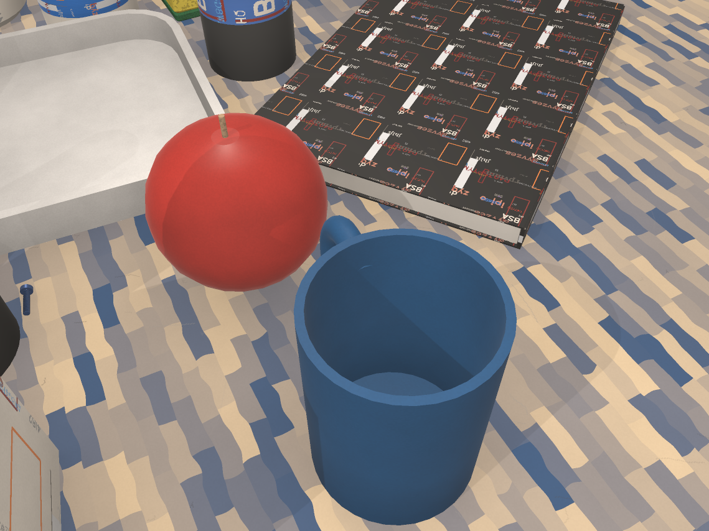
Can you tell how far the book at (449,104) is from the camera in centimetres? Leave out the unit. 38.5
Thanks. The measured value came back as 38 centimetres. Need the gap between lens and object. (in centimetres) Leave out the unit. 38
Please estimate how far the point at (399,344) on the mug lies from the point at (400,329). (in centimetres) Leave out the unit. 1.1
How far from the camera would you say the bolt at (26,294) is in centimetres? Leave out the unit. 30.2
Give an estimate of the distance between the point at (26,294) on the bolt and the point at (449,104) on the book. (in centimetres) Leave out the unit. 24.8
